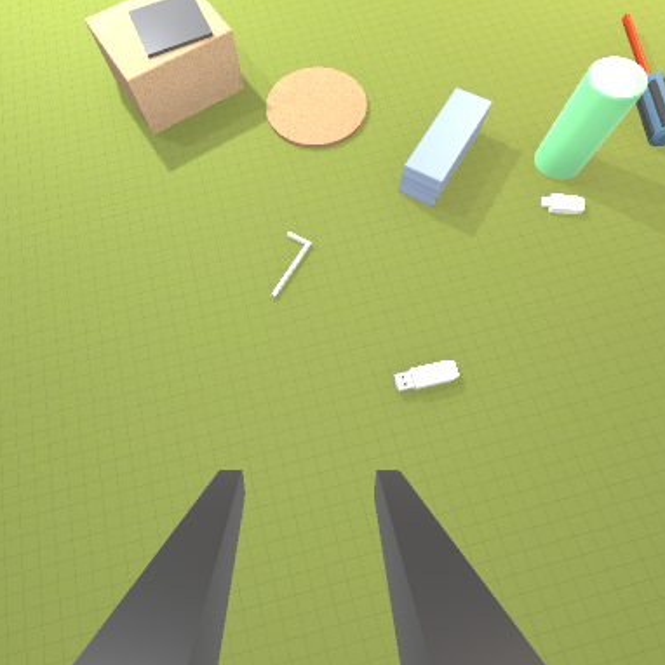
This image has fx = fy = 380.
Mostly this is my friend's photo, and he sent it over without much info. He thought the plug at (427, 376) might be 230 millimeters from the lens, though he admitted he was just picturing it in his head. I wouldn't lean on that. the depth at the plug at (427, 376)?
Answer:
271 millimeters
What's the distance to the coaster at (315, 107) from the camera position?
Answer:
370 millimeters
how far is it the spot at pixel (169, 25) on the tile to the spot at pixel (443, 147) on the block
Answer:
243 millimeters
